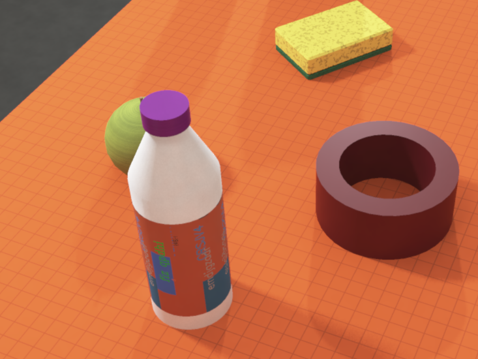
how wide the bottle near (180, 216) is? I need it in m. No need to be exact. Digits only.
0.06
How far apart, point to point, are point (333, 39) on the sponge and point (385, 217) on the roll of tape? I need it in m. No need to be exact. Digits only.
0.27
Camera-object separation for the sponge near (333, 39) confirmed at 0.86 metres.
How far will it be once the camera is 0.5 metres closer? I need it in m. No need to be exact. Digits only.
0.36
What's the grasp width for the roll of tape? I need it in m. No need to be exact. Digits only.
0.11
